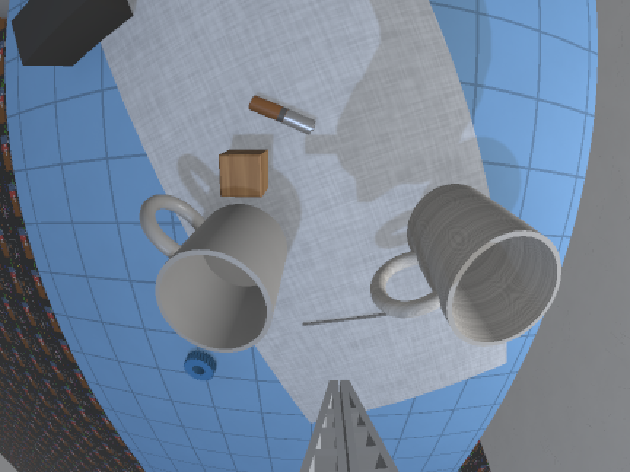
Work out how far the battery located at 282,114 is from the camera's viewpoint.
198 millimeters

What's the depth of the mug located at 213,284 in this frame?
240 millimeters

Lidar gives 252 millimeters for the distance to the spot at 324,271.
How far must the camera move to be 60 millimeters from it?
192 millimeters

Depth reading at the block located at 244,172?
196 millimeters

